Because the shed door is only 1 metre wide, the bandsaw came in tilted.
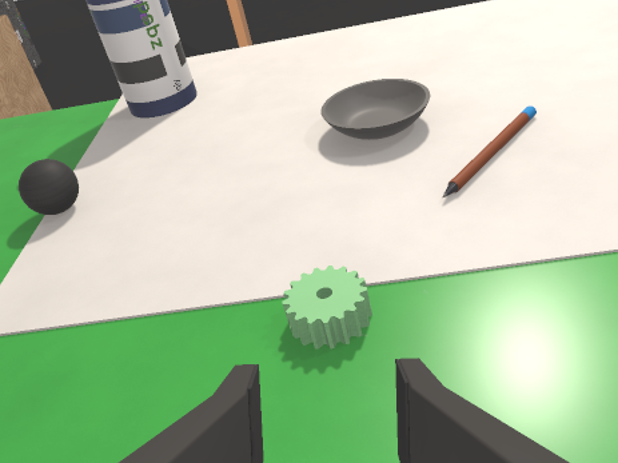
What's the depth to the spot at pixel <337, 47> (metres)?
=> 0.633
